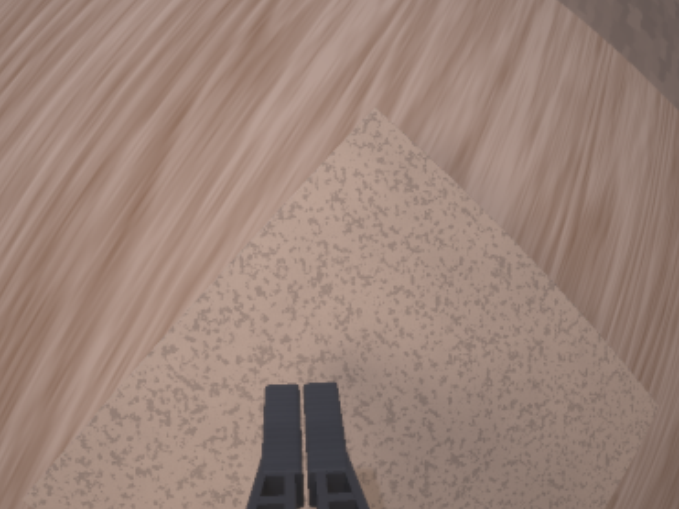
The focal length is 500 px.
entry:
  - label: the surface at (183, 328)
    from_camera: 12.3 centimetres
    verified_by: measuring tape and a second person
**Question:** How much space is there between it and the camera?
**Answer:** 12.3 centimetres, going by the figure you gave.

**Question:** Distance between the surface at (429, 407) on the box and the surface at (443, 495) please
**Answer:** It comes to 2.8 centimetres.

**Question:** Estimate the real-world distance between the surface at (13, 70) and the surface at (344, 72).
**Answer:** 15.9 centimetres

